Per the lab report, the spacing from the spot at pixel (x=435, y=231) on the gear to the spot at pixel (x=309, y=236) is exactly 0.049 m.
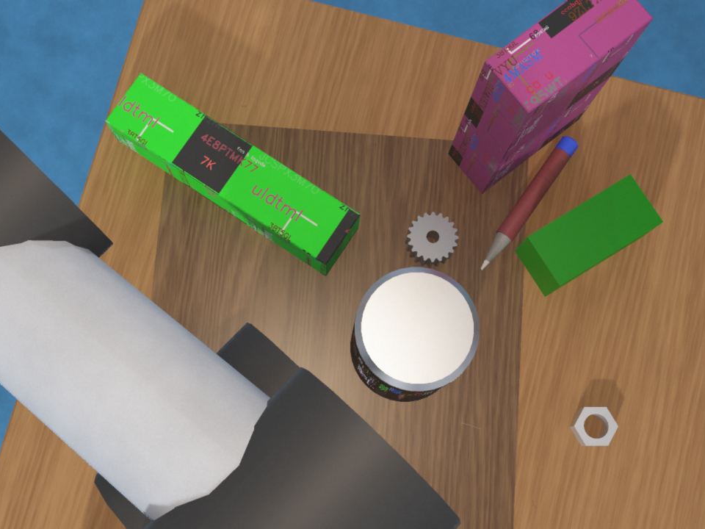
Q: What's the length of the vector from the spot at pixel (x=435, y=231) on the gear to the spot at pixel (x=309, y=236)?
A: 0.049 m
